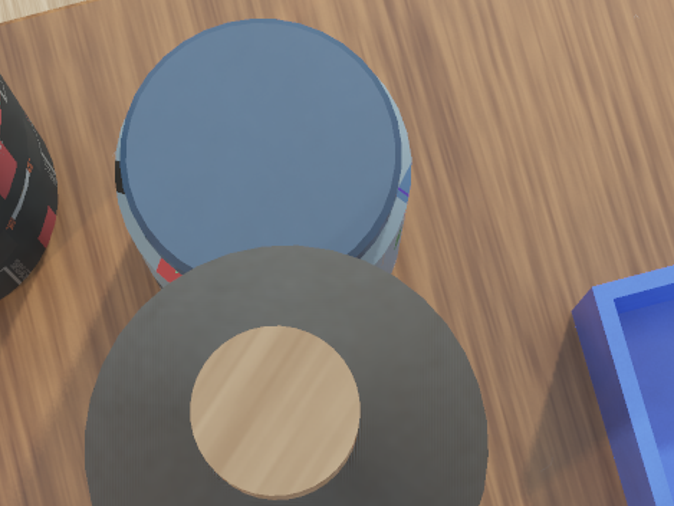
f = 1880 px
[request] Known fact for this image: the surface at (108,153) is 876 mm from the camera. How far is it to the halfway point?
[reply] It works out to 438 mm.
